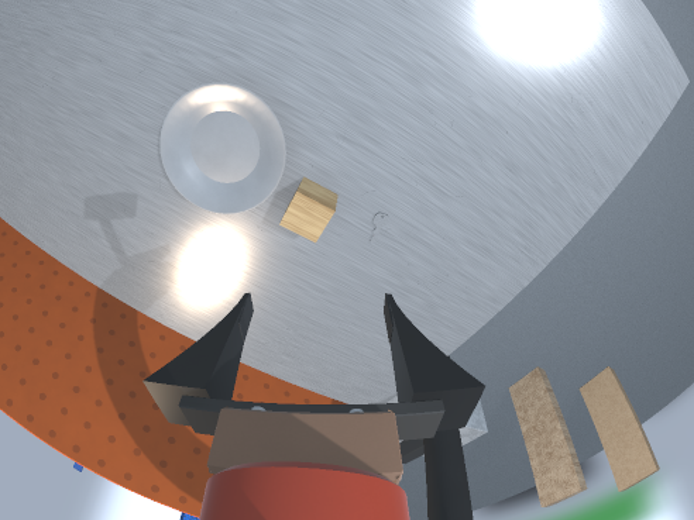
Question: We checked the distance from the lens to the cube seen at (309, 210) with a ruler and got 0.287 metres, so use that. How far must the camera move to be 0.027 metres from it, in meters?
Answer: 0.26

